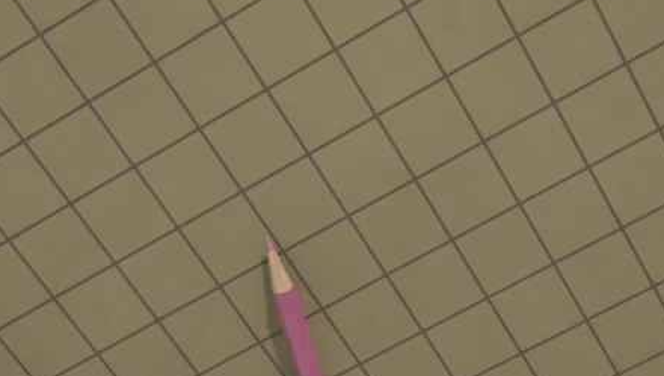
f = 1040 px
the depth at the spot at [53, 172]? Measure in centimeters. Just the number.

30

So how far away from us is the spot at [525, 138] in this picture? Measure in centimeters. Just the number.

29.6

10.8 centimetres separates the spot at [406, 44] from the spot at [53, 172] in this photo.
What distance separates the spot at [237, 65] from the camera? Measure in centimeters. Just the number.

28.8

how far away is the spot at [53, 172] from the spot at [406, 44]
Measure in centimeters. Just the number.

10.8

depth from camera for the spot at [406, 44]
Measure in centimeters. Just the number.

28.6

